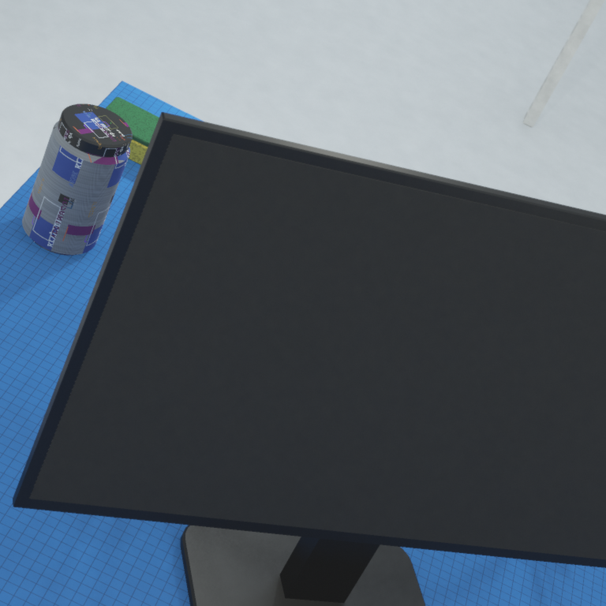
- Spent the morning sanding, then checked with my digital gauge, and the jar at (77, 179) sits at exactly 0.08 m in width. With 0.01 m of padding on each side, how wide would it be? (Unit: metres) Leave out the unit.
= 0.1
